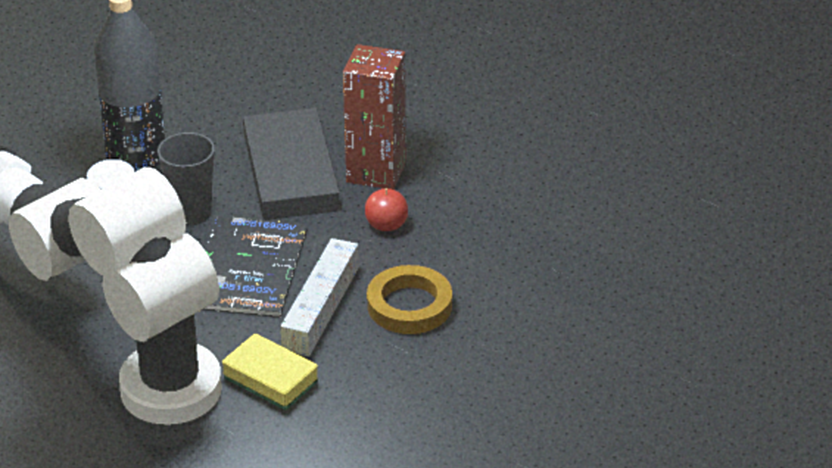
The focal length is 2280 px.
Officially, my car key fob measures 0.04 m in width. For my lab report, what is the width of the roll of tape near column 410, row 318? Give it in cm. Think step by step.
Depth ≈ 306.7 cm
Endpoints: (367, 299), (451, 299)
Span in the image = 451 - 367 = 84 px
Actual span = depth · span in the image / focal length = 306.7 · 84 / 2280 = 11.3 cm
